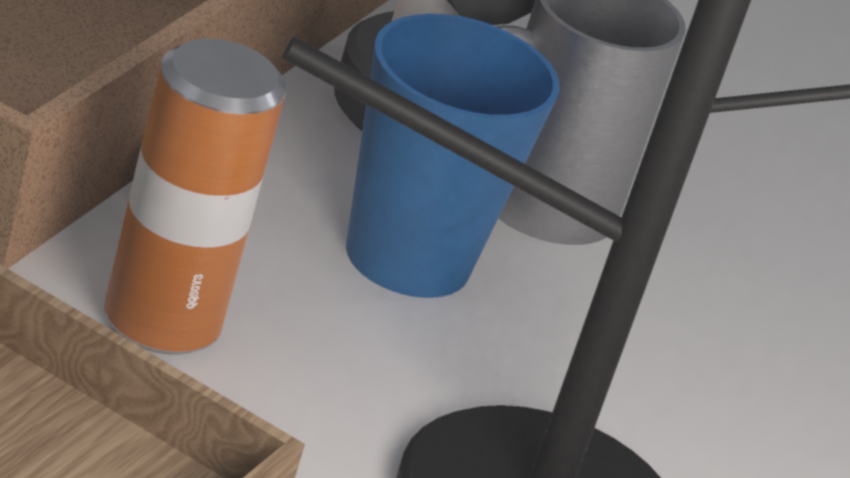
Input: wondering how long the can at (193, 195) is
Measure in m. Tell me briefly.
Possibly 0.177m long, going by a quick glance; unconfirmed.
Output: Roughly 0.14m at its longest.
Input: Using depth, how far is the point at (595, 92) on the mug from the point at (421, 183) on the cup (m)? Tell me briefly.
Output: Close to 0.111m.
